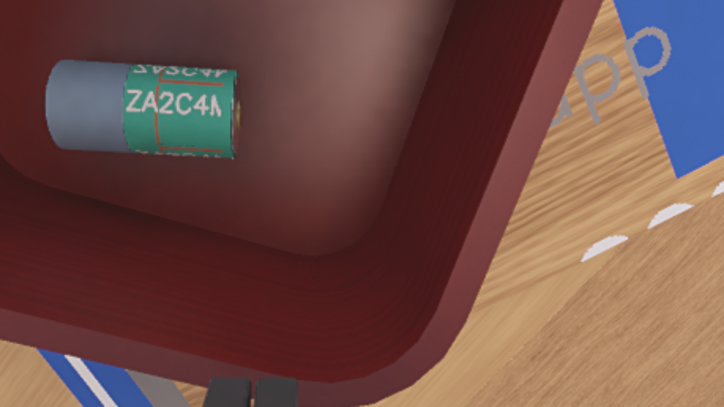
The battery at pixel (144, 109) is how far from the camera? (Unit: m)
It's roughly 0.128m from the lens.

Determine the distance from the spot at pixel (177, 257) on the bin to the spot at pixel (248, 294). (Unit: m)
~0.025m

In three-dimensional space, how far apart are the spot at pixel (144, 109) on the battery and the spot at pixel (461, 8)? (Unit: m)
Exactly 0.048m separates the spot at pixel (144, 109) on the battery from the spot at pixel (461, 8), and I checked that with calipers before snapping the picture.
It comes to 0.048m.

